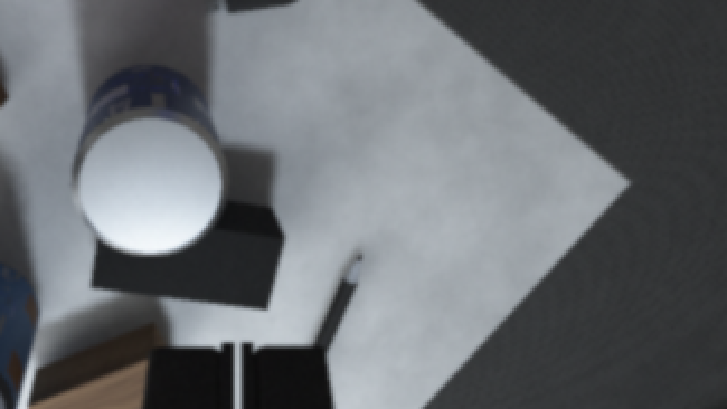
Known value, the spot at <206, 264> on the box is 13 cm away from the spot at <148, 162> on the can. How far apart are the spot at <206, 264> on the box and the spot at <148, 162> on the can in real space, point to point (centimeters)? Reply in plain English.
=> Between the spot at <206, 264> on the box and the spot at <148, 162> on the can, the distance is 13 cm.
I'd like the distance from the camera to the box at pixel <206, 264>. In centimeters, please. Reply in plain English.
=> The box at pixel <206, 264> has a depth from the camera of 53 cm.
